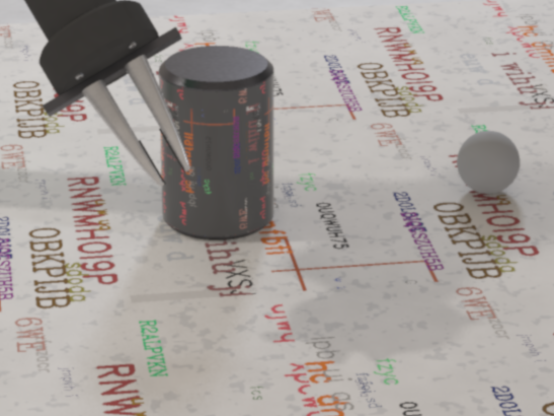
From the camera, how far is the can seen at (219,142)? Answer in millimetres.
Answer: Approx. 1286 mm.
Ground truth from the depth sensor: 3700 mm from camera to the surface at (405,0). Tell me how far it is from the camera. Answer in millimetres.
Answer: 3700 mm.
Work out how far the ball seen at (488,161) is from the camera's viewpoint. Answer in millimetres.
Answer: Approx. 1361 mm.
